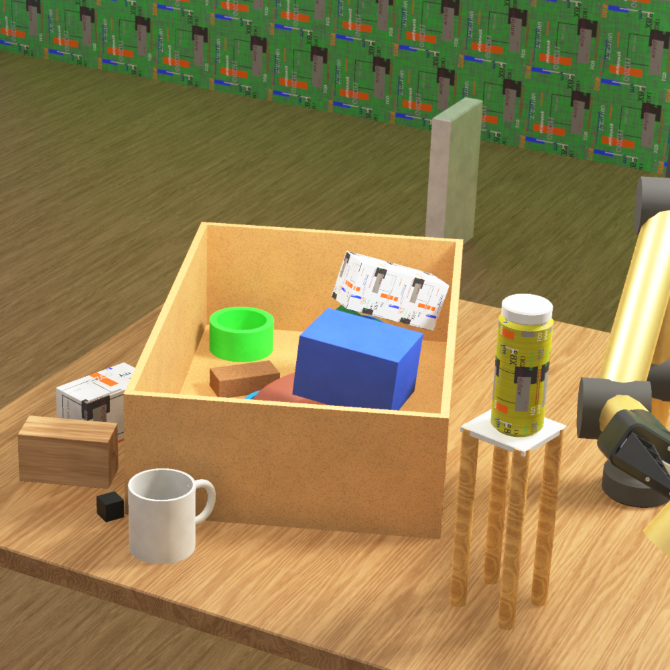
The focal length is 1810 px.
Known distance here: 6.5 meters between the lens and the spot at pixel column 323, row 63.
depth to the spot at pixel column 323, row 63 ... 6.5 meters
